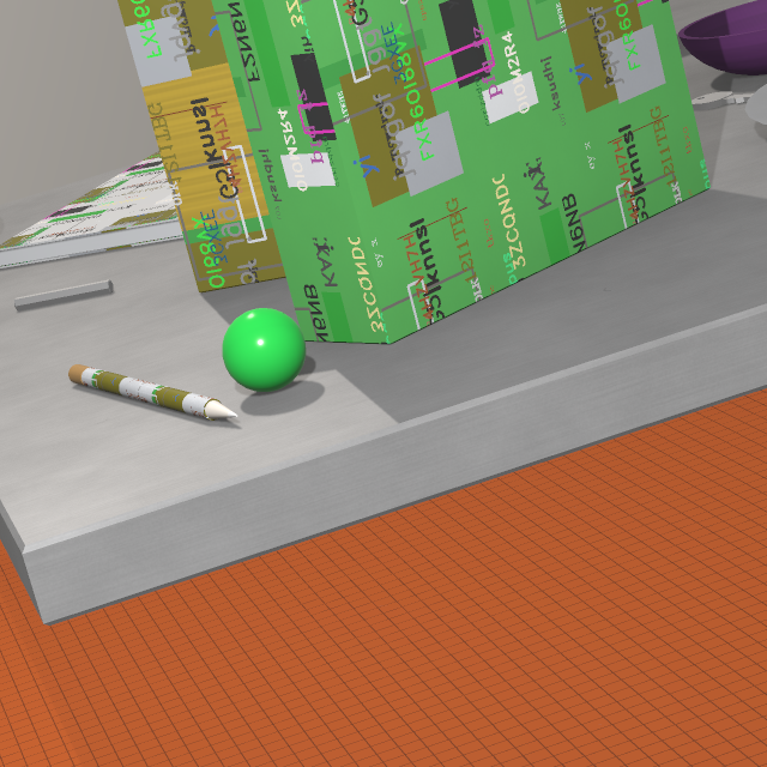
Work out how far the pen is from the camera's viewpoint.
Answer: 98 cm
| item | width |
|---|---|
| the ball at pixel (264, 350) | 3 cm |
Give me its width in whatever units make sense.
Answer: 3 cm
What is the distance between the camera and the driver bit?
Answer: 118 cm
